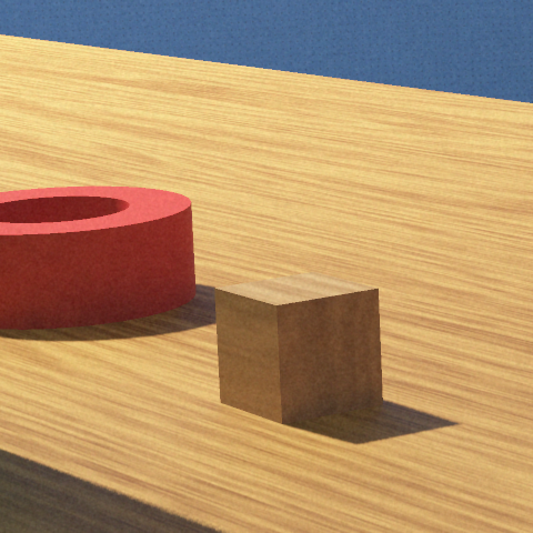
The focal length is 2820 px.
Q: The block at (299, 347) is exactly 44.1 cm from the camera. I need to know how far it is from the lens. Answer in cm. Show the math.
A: Depth: about 44.1 cm (as stated)
No estimate is needed, so the answer is 44.1 cm.
